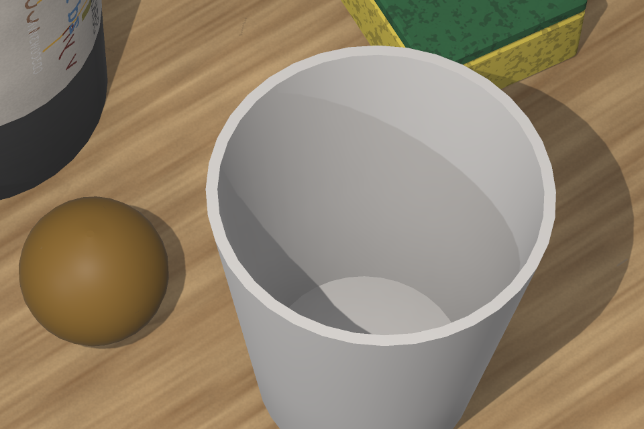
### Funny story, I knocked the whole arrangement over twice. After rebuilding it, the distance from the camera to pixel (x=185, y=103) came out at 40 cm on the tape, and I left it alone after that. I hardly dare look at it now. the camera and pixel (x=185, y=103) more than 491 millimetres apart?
no

